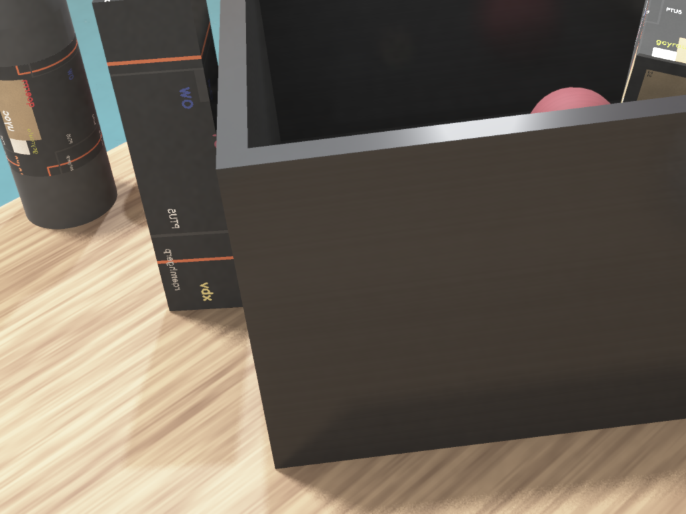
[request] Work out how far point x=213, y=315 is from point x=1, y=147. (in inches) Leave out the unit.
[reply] 85.9
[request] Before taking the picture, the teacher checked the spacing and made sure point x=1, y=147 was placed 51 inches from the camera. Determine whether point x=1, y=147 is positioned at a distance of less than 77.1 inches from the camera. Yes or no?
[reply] Yes.
